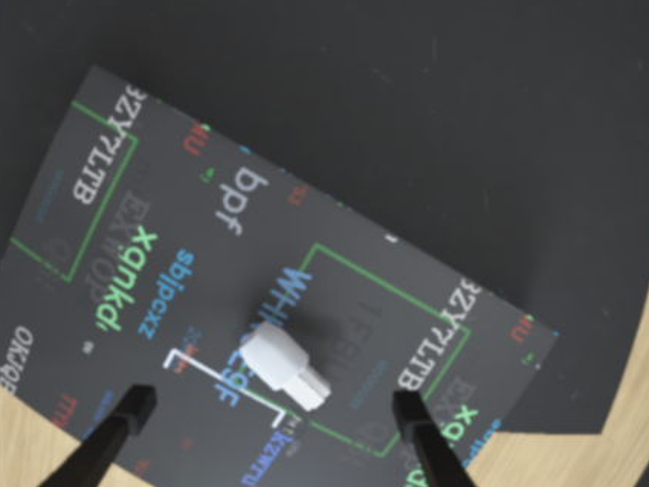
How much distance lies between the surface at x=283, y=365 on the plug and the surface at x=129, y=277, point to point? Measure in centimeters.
Straight line: 7 centimeters.
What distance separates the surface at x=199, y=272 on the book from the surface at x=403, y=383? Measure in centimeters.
Straight line: 9.2 centimeters.
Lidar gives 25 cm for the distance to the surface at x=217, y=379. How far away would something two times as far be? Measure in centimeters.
That would be 50 centimeters.
